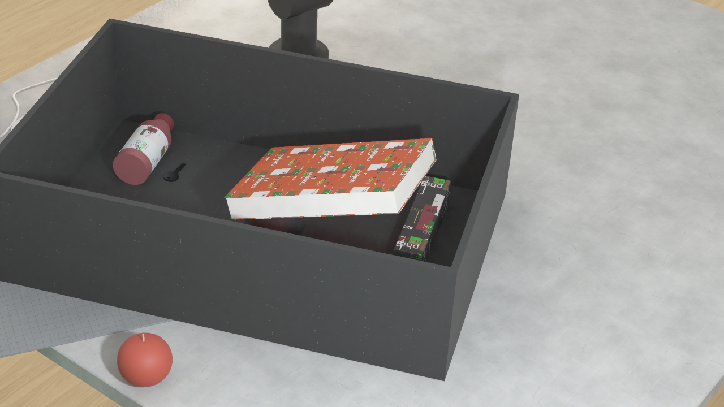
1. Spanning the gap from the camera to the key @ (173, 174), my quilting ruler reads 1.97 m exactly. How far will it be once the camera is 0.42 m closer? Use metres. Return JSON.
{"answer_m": 1.55}
